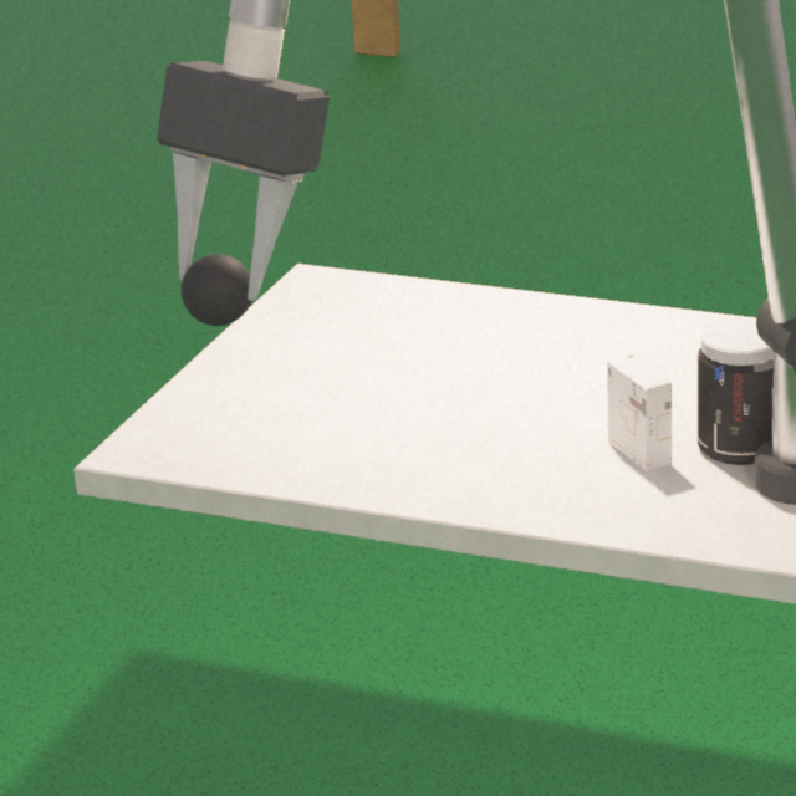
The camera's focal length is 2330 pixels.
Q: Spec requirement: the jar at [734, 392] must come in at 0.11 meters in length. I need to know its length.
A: 0.13 meters
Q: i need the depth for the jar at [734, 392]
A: 2.12 meters
